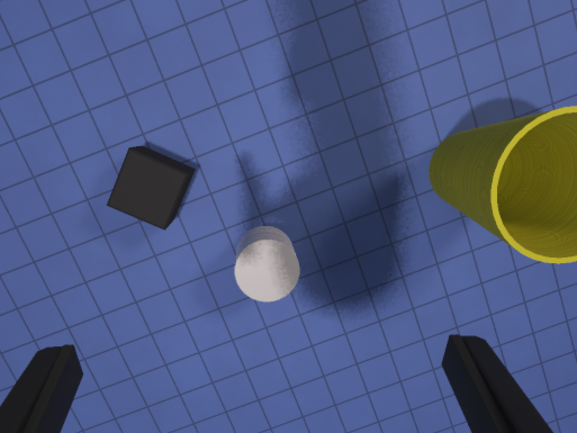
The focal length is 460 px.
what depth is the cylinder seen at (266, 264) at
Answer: It's roughly 302 mm from the lens.
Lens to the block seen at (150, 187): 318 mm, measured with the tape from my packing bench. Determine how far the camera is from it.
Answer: Using the given value, 318 mm.
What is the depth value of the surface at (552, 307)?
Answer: The camera is 410 mm from the surface at (552, 307).
